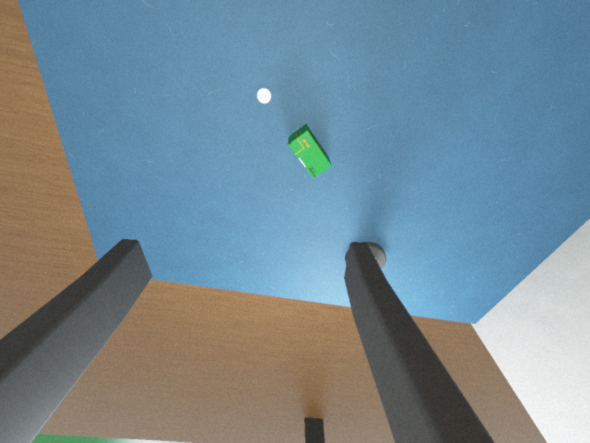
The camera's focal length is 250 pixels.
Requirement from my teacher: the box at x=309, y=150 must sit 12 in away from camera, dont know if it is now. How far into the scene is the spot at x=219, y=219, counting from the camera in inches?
20.2 in
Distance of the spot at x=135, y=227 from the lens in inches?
20.6 in
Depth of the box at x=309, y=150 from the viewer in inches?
15.3 in
